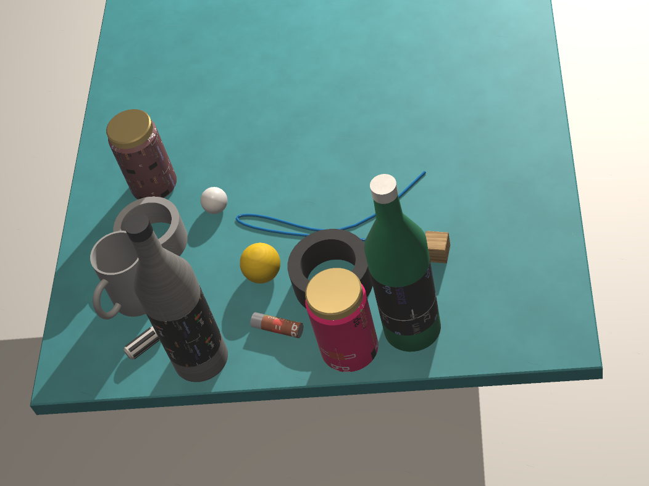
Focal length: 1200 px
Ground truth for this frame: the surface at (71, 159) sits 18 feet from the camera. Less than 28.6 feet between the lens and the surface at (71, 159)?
yes

